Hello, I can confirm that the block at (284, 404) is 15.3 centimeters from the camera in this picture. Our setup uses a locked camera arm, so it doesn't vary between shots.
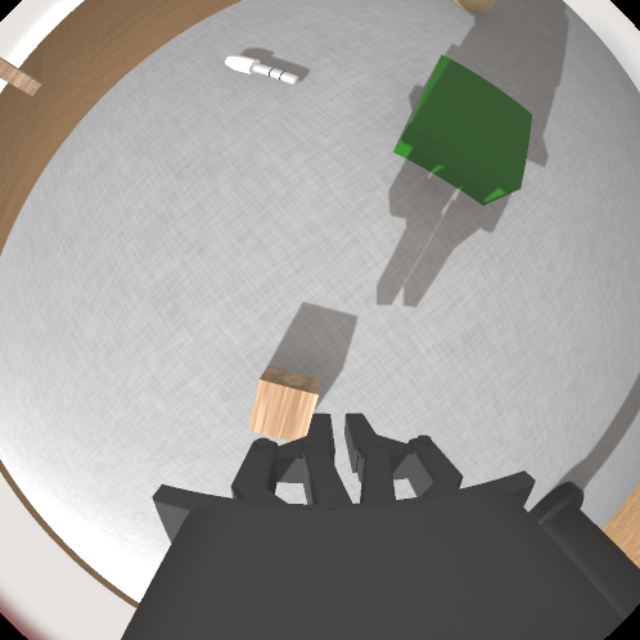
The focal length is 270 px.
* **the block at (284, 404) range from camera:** 15.3 centimeters.
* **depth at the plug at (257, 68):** 13.9 centimeters.
